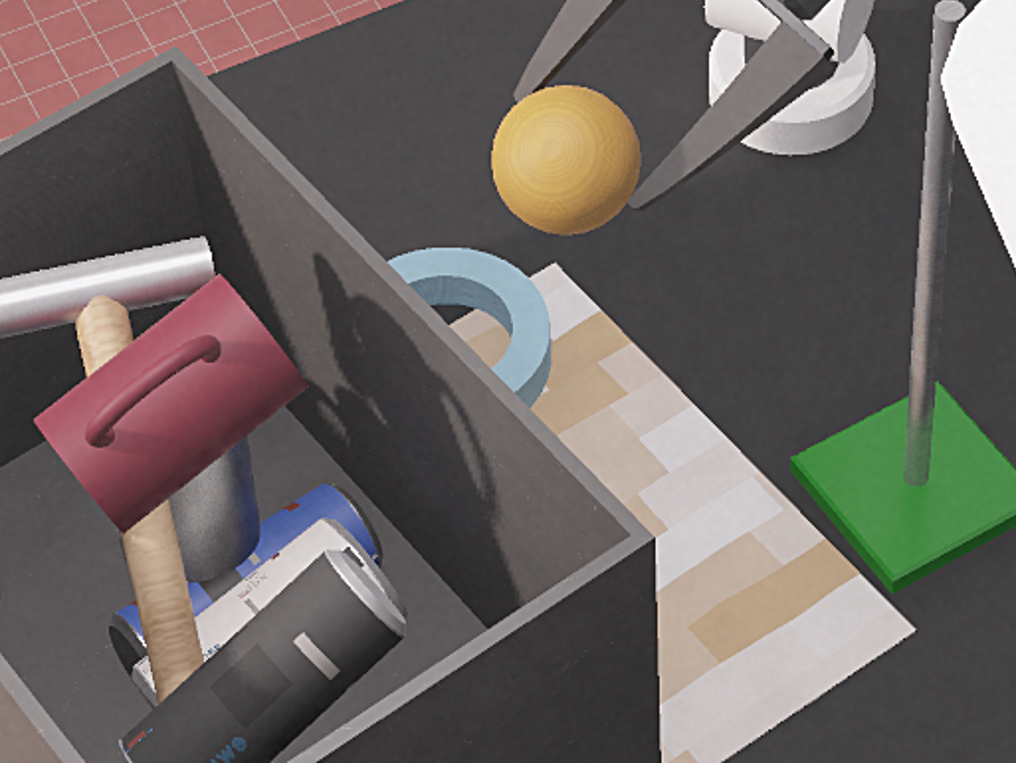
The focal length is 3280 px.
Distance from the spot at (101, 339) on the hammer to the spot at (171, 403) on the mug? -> 0.06 m or so.
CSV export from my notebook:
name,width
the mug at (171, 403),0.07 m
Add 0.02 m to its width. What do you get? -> It works out to 0.09 m.
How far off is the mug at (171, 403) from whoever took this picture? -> It's 1.59 m away.
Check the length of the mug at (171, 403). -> It's 0.11 m long.
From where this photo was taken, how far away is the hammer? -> The depth is 1.64 m.
